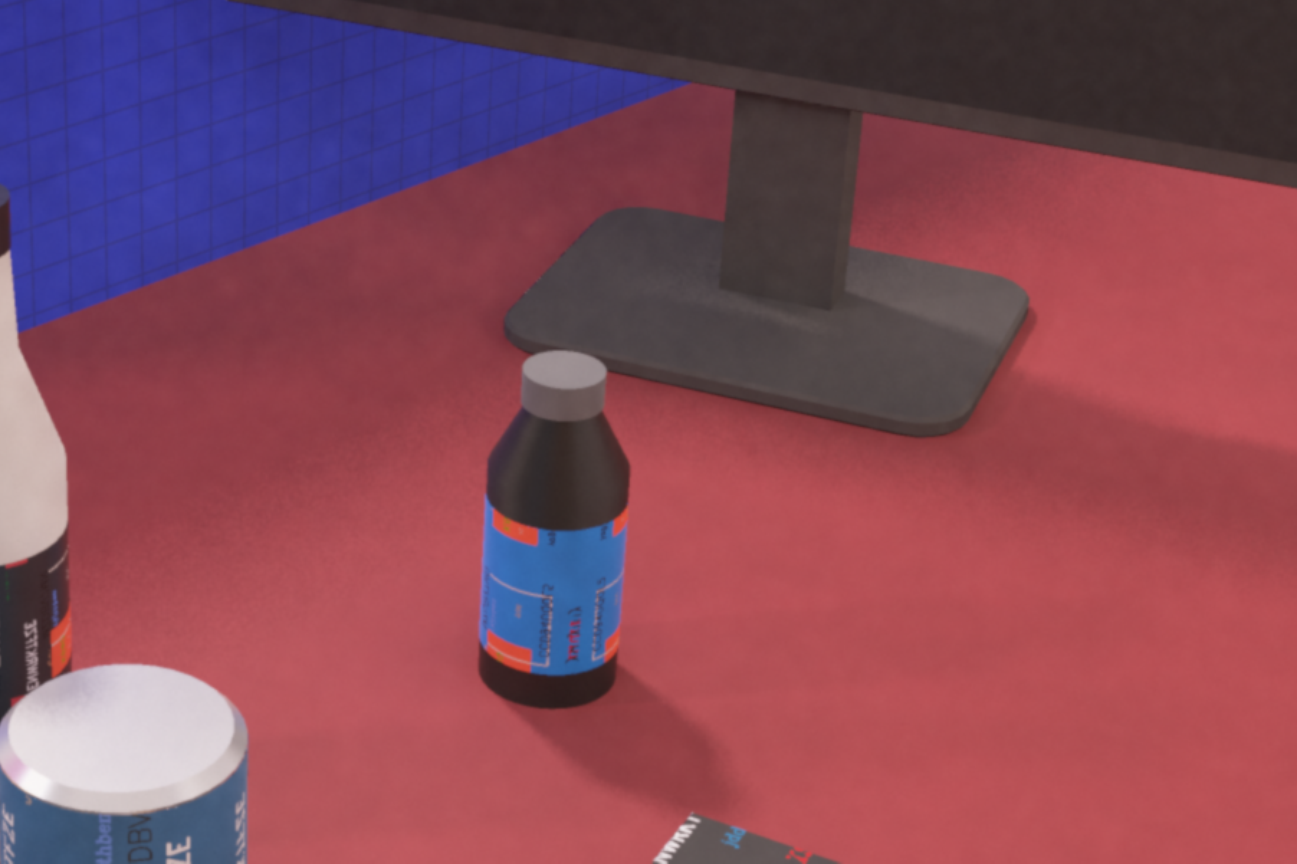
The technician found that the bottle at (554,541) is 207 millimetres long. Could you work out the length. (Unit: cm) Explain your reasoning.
Actual span ≈ 20.7 cm (given)
Answer: 20.7 cm
